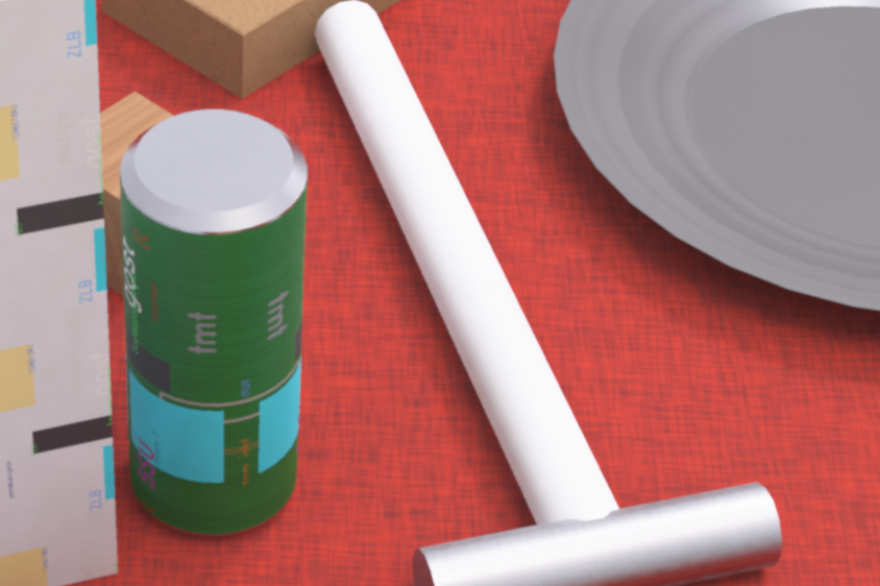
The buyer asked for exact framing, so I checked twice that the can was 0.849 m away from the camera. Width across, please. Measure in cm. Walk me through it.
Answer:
Depth: about 84.9 cm, as given
Endpoints: (125, 322), (301, 322)
Size in the image = 301 - 125 = 176 px
Focal length: about 2520 px
True size = depth * size in the image / focal length = 84.9 * 176 / 2520 = 5.9 cm
